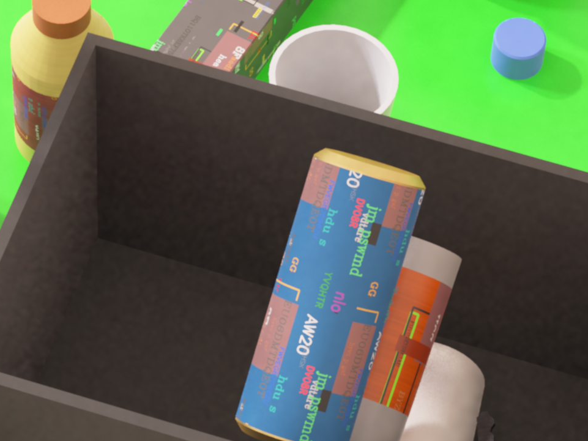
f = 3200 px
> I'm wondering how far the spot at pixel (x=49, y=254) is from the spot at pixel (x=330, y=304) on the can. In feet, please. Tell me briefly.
Roughly 0.6 ft.
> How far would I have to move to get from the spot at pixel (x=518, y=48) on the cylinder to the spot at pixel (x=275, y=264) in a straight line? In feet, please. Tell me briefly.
Just about 0.6 ft.
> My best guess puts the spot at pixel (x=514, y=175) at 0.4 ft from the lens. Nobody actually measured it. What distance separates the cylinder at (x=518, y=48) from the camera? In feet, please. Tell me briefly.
It's roughly 5.7 ft from the lens.
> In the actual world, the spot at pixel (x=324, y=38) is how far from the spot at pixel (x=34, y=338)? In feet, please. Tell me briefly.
Roughly 0.7 ft.
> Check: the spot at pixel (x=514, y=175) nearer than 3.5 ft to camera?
No
